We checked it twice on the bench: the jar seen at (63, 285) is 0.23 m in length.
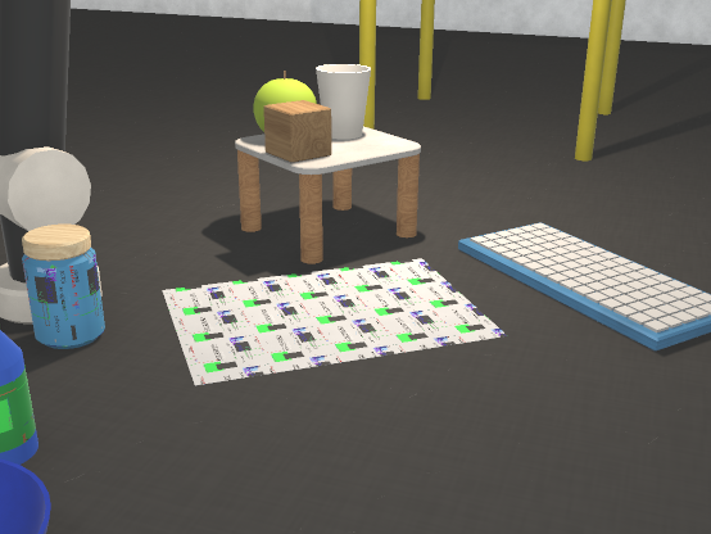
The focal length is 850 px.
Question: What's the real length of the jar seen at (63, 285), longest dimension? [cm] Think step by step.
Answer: Actual size = 23.0 cm (your figure)
So the length is 23.0 cm.
